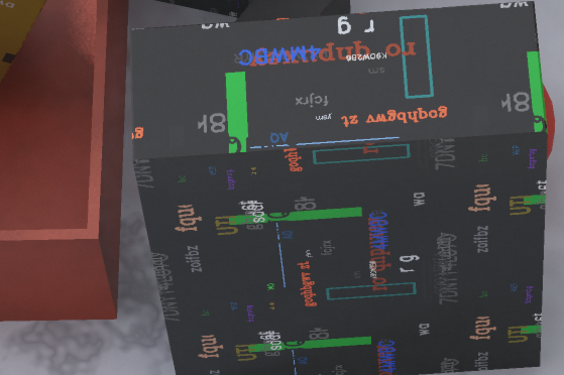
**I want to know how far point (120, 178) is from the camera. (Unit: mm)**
1396 mm.

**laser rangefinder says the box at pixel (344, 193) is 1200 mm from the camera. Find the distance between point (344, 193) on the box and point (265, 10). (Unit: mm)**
222 mm.

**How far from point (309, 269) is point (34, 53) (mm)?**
233 mm.

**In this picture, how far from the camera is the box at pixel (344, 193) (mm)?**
1200 mm.

